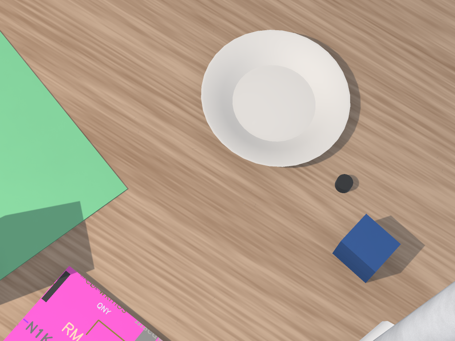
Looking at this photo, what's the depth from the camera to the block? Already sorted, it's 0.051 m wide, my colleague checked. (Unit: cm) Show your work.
Actual size = 5.1 cm (given)
Edges: (348, 232), (383, 263)
Size in pixels = √((383 − 348)² + (263 − 232)²) = 47 px
Focal length ≈ 960 px
Depth = focal length × actual size ÷ size in pixels = 960 × 5.1 ÷ 47 = 104.2 cm
